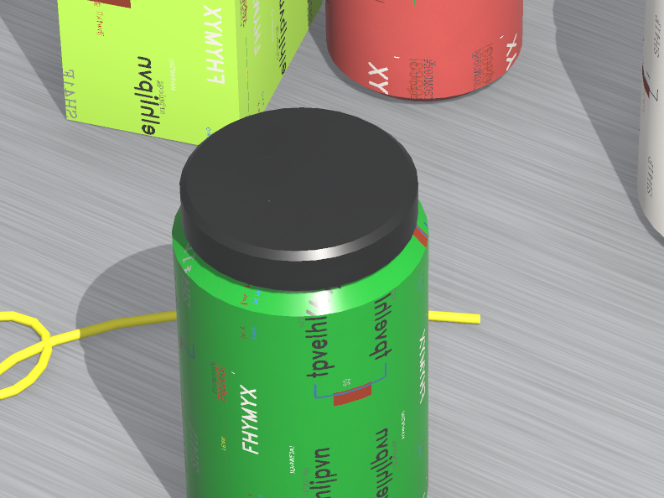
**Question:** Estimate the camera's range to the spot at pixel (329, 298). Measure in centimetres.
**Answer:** 108.7 cm.

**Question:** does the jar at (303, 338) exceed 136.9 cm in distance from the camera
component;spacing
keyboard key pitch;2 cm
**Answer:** No.

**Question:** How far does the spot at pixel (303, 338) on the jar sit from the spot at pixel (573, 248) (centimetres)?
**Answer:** 20.1 cm.

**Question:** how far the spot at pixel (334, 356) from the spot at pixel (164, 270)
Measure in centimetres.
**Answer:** 17.8 cm.

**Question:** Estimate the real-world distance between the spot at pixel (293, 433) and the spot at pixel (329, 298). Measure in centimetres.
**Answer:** 4.9 cm.

